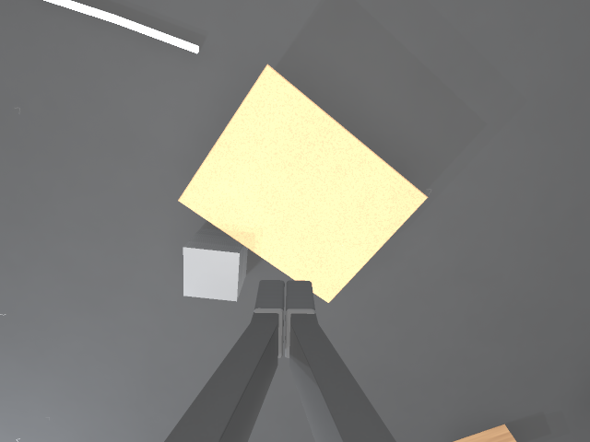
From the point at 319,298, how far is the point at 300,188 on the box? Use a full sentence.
Between the point at 300,188 on the box and the point at 319,298, the distance is 0.12 metres.
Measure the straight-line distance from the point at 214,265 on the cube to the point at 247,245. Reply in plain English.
Straight-line distance, the point at 214,265 on the cube to the point at 247,245: 0.03 metres.
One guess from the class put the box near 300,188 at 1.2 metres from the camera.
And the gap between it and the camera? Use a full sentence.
The box near 300,188 has a depth from the camera of 0.22 metres.
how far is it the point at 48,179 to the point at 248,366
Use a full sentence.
Measured in 3D, the distance from the point at 48,179 to the point at 248,366 is 0.28 metres.
